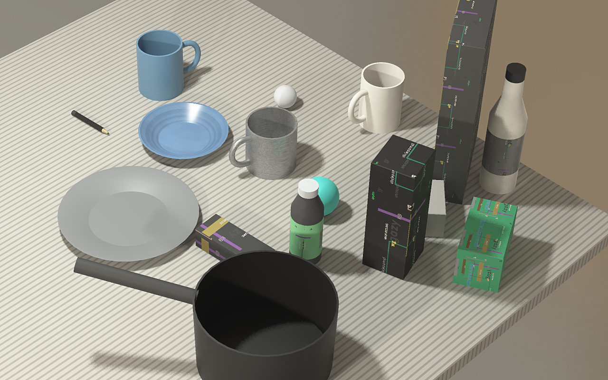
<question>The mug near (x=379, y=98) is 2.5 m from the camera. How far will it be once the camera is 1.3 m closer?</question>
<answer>1.2 m</answer>
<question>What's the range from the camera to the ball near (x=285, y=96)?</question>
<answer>2.57 m</answer>
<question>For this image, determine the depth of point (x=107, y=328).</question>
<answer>2.17 m</answer>
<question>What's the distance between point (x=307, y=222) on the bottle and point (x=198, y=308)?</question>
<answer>0.24 m</answer>
